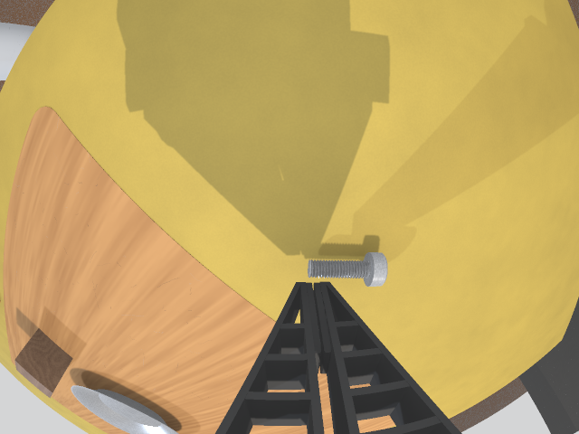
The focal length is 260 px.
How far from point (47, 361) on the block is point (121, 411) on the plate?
The distance is about 12.6 cm.
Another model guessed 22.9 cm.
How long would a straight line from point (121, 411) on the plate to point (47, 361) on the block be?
I get 12.6 cm.
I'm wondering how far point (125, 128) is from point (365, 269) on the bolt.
Just about 11.9 cm.
